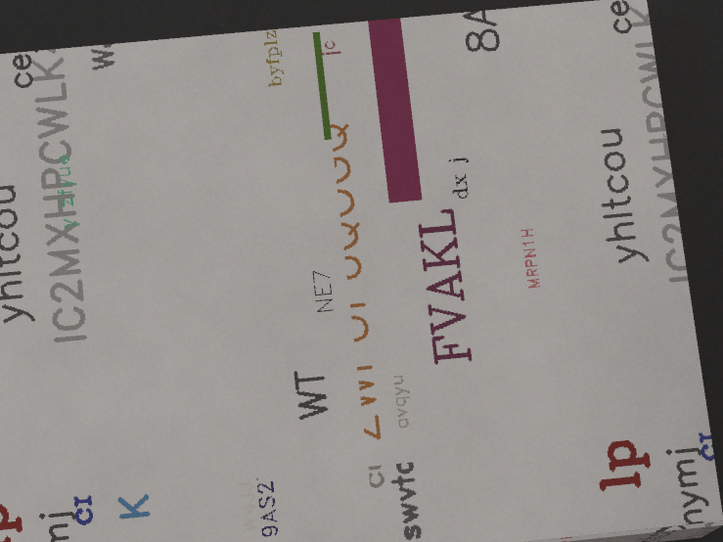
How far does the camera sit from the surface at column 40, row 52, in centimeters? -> Roughly 57 centimeters.
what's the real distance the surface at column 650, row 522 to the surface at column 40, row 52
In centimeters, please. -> Roughly 20 centimeters.
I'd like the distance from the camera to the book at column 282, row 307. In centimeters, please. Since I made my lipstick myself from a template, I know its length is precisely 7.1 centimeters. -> Roughly 55 centimeters.
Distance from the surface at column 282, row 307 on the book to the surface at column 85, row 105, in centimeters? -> Roughly 8 centimeters.
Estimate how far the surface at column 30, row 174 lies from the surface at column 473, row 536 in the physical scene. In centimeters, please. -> Roughly 15 centimeters.
